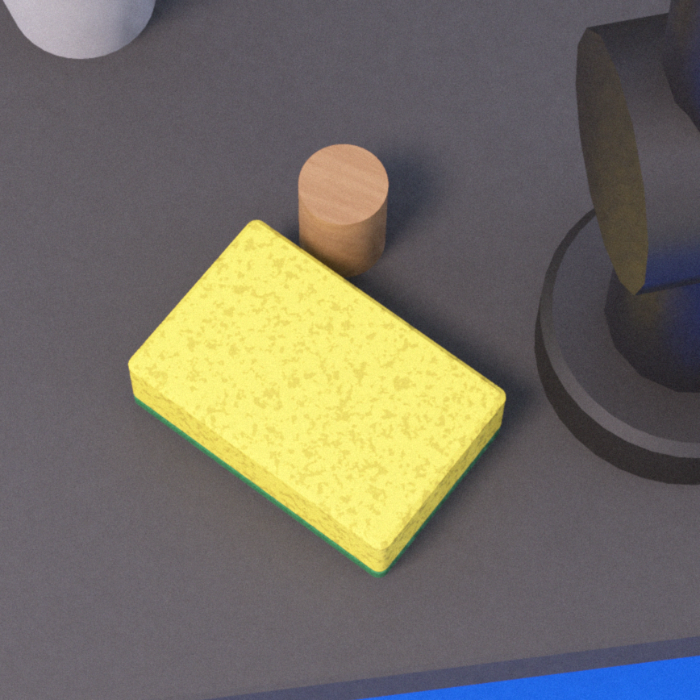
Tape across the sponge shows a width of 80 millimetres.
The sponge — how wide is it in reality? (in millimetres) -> 80 millimetres
